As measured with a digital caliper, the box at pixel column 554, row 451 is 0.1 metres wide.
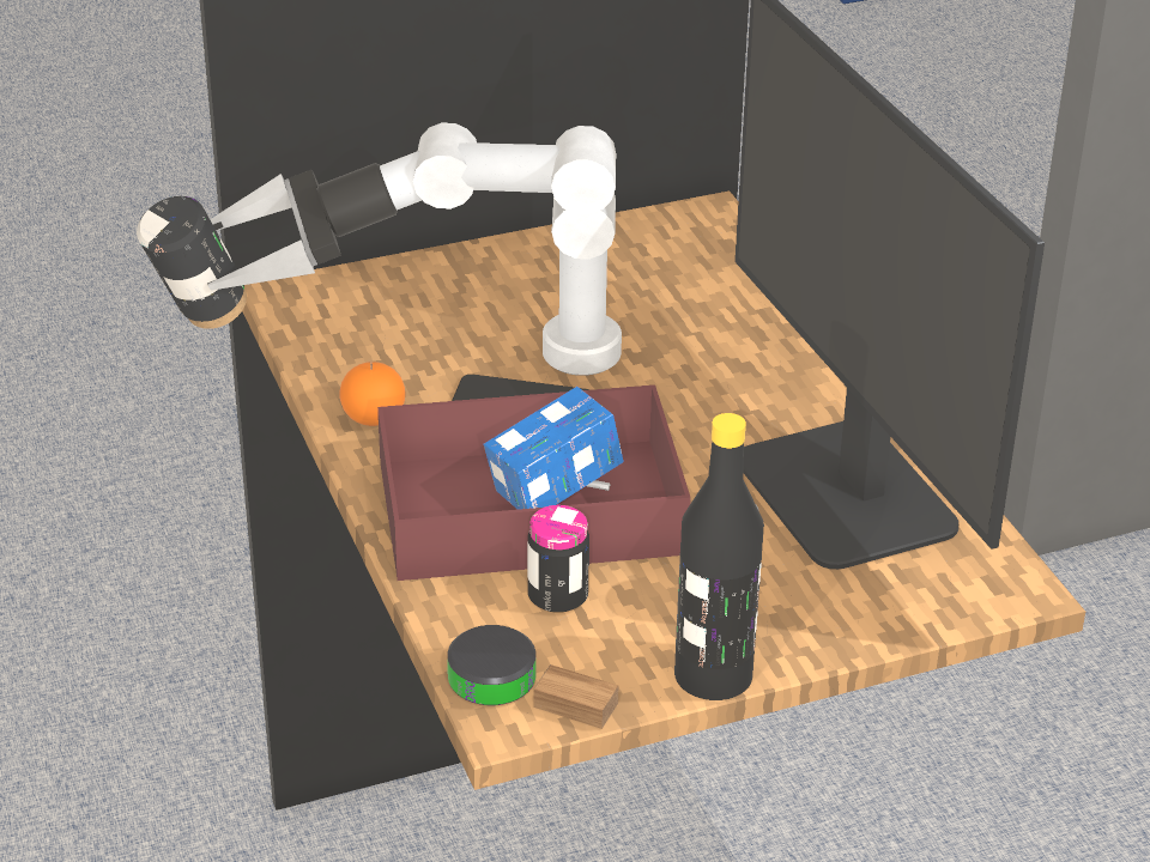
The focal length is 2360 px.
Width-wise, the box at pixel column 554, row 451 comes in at 0.1 metres.
